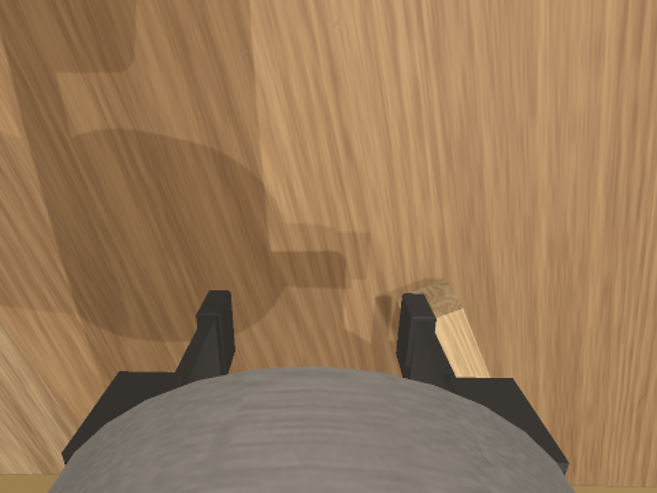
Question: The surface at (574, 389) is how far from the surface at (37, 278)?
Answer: 25.7 cm or so.

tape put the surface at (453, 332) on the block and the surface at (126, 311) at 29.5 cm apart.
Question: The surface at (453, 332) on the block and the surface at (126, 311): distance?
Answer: Straight line: 29.5 cm.

